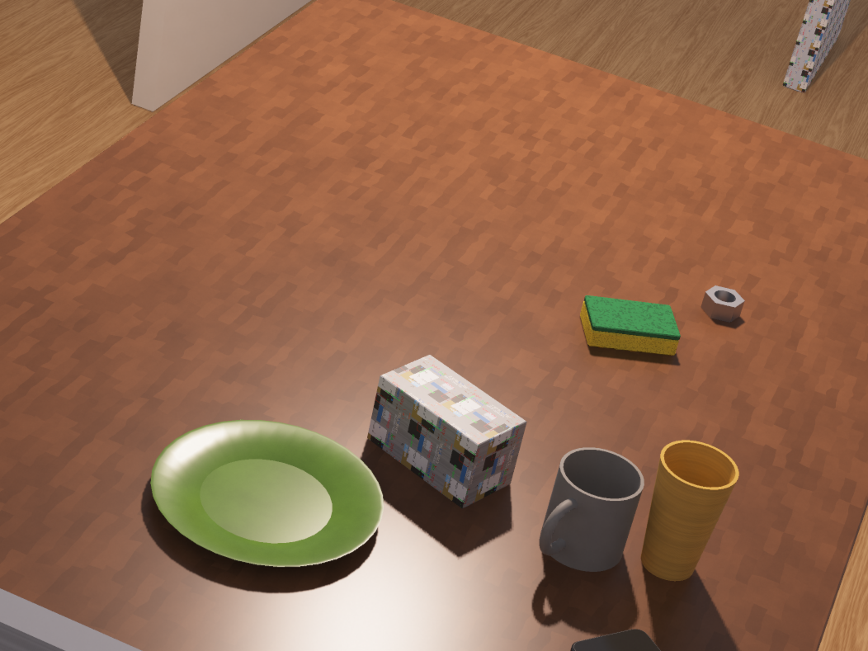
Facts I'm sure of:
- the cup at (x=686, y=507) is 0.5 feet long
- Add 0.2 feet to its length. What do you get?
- Going by the figure you gave, it's 0.7 feet.
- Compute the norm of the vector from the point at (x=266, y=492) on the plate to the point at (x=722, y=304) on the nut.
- Straight line: 2.6 feet.
